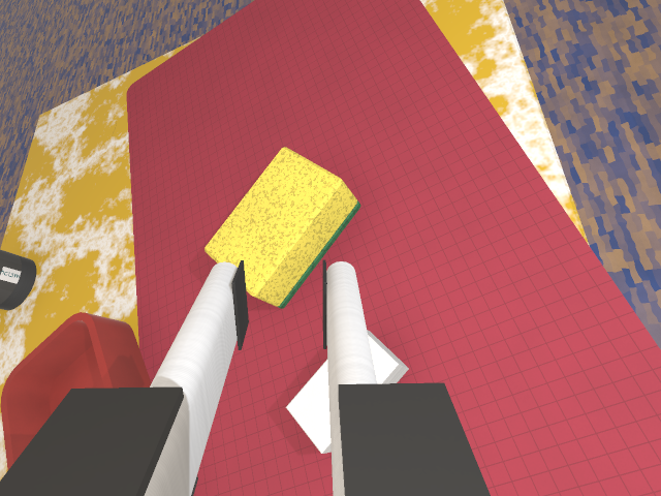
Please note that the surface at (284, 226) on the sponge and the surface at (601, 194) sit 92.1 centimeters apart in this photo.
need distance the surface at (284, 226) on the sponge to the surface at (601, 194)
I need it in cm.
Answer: 92.1 centimeters
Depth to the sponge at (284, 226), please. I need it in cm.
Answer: 26.1 centimeters
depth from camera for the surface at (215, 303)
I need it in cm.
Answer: 9.9 centimeters
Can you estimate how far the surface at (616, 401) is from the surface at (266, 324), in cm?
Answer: 20.4 centimeters
